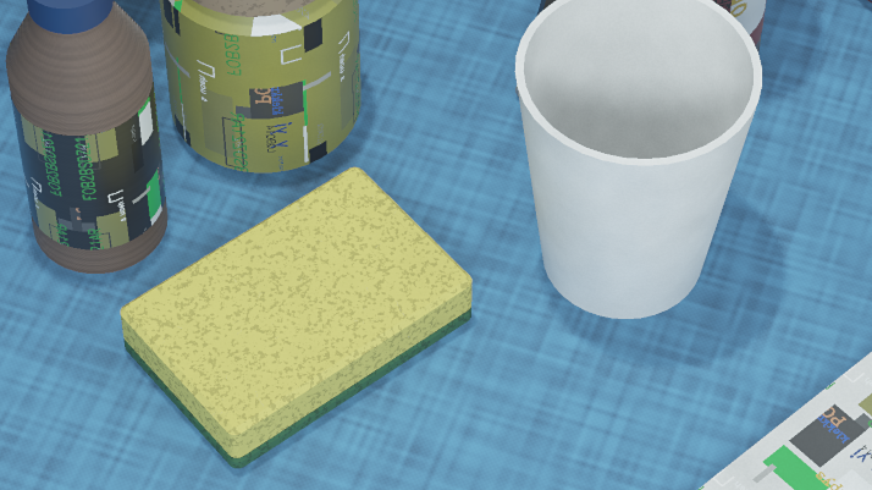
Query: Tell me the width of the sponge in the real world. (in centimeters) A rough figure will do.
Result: roughly 8 cm
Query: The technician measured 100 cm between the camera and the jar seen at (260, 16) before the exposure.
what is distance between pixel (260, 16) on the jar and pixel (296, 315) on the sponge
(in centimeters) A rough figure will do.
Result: roughly 10 cm
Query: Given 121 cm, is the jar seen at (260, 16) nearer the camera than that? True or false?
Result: true
